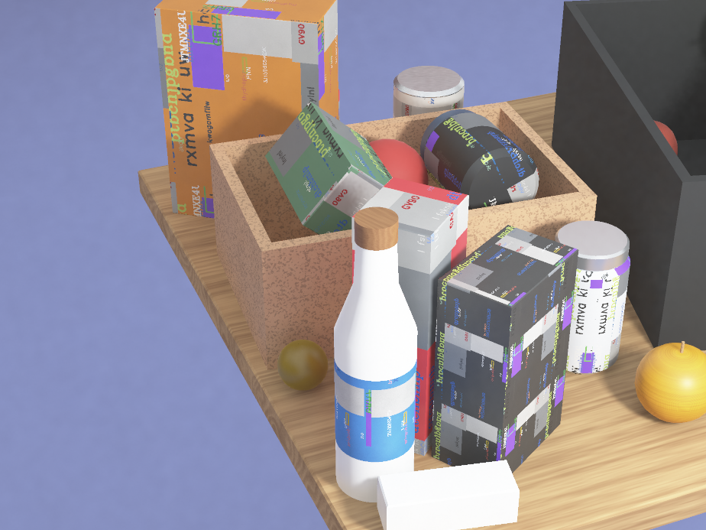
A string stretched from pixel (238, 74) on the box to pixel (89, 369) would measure 143.9 cm.
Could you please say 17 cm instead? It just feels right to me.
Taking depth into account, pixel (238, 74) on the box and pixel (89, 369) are 143.9 cm apart.
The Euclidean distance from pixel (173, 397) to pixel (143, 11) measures 201.3 cm.
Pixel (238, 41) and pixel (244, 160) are 11.1 cm apart.
